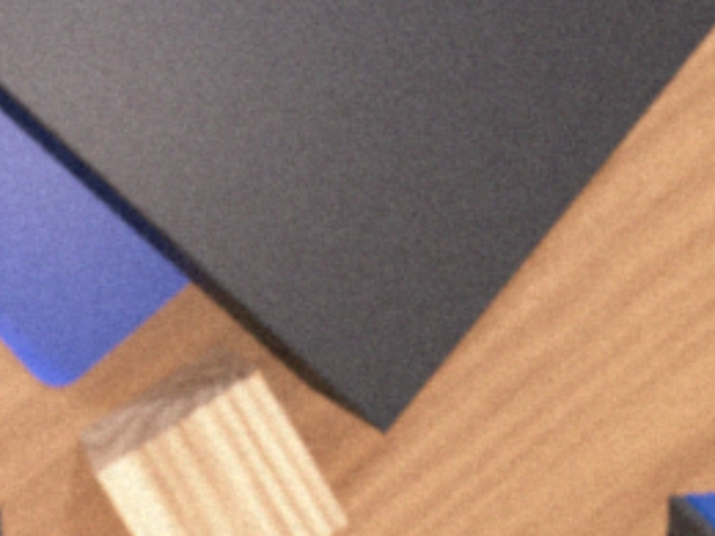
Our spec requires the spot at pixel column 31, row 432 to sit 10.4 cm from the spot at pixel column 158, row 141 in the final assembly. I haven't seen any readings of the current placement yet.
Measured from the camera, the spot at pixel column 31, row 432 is 26.3 cm away.
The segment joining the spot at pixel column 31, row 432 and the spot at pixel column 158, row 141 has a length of 9.6 cm.
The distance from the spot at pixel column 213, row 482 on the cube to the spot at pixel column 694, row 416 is 16.9 cm.
